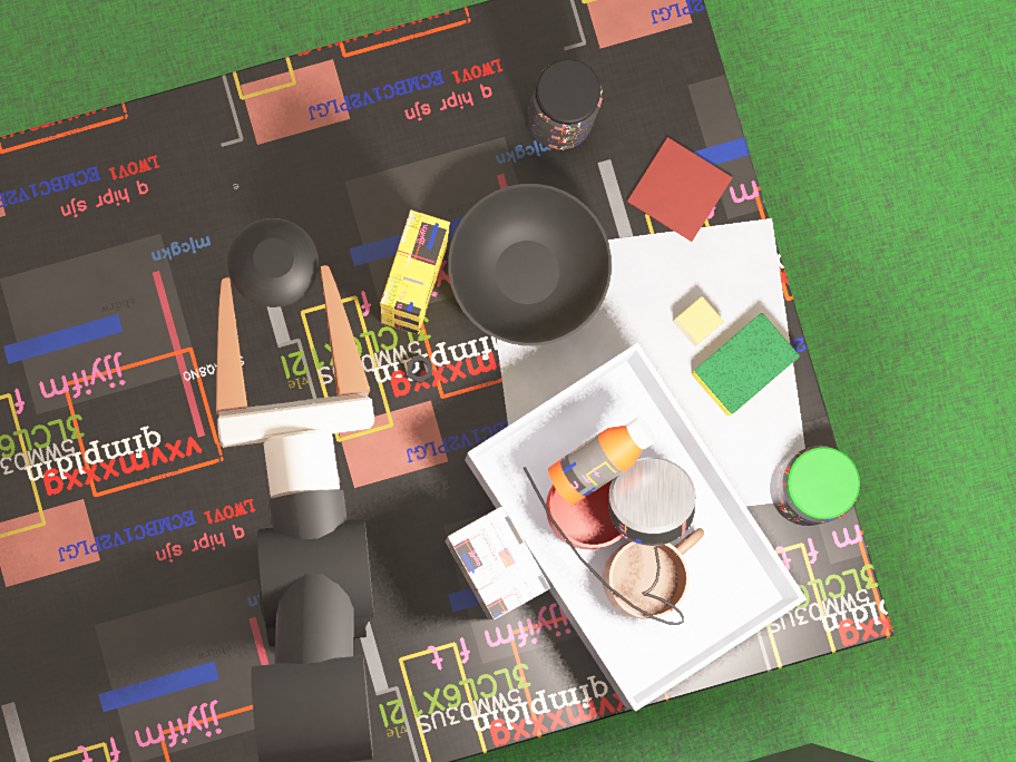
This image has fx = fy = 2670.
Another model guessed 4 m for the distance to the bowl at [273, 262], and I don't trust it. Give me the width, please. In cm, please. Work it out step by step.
Depth ≈ 241.1 cm
Edges: (227, 262), (318, 262)
Span in the image = 318 − 227 = 91 px
Real span = depth × span in the image / focal length = 241.1 × 91 / 2670 = 8.2 cm
